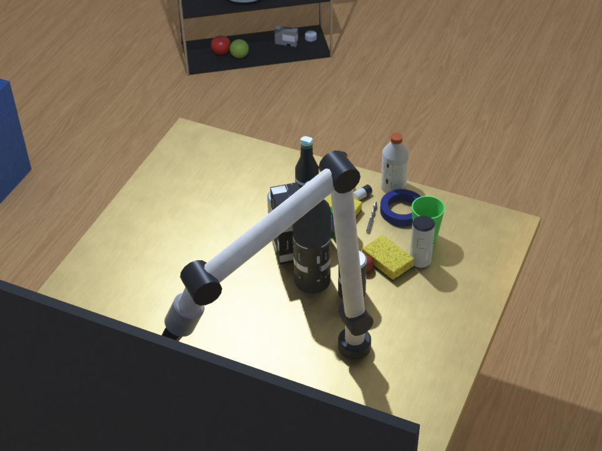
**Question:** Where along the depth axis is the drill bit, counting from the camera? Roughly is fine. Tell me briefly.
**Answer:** Maybe 2.8 meters.

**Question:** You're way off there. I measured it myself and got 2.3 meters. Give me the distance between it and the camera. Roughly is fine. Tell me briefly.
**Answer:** It's 2.3 meters away.

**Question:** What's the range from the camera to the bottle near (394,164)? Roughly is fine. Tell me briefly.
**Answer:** The camera is 2.3 meters from the bottle near (394,164).

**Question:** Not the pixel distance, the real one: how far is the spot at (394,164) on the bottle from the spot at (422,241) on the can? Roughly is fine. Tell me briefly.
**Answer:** I get 0.2 meters.

